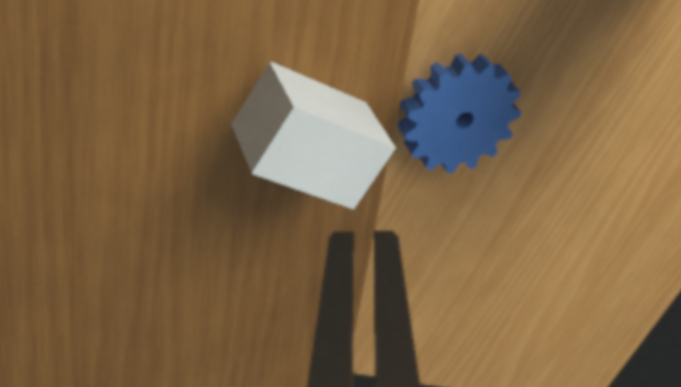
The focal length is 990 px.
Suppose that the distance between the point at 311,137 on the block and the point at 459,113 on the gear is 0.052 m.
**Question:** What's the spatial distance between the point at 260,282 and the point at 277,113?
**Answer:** around 0.072 m

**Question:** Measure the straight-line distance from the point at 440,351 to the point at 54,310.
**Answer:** around 0.131 m

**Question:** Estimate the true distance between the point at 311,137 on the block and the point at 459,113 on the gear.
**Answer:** 0.052 m

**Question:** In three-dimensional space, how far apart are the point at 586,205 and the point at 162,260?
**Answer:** around 0.137 m

